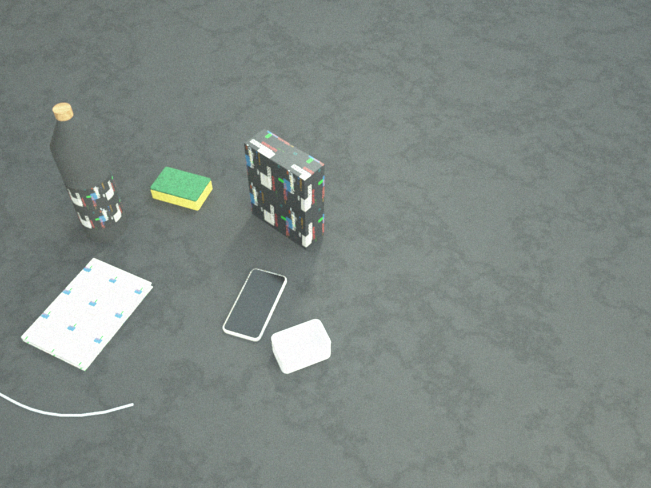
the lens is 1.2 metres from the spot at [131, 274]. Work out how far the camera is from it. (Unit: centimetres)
120

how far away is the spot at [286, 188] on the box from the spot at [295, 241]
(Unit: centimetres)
13.4

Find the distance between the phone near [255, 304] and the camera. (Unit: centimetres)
116.5

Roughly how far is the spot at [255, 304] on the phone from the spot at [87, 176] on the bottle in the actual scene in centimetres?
36.4

